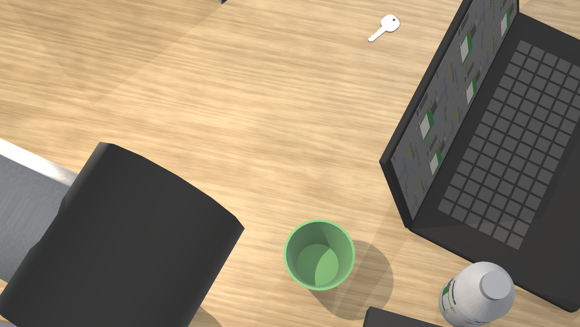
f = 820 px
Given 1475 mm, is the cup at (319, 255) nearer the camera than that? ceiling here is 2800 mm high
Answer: Yes
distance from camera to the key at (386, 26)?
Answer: Roughly 1114 mm from the viewpoint.
